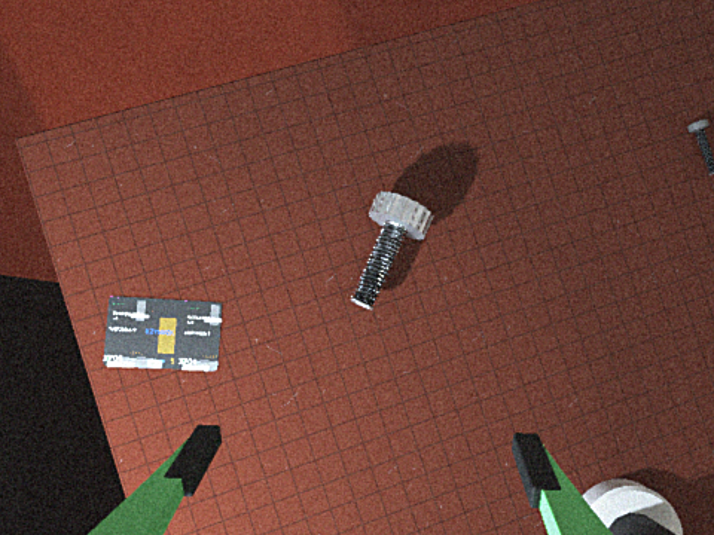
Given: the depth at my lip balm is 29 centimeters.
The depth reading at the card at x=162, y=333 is 39 centimeters.
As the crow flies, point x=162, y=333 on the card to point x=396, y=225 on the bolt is 20 centimeters.
